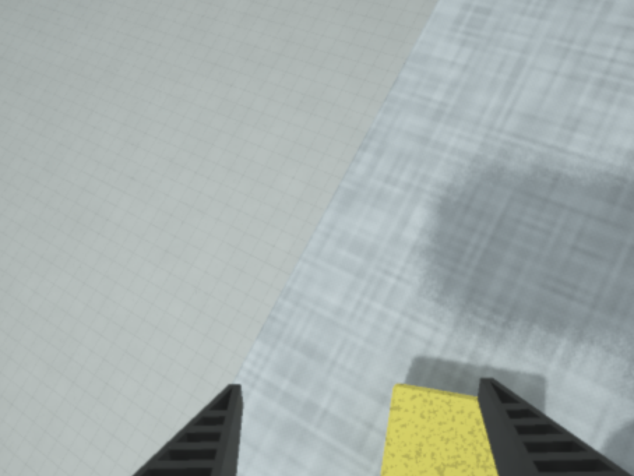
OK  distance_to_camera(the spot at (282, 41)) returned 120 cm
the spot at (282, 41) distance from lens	120 cm
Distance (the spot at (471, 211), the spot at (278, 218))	81 cm
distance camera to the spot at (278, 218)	107 cm
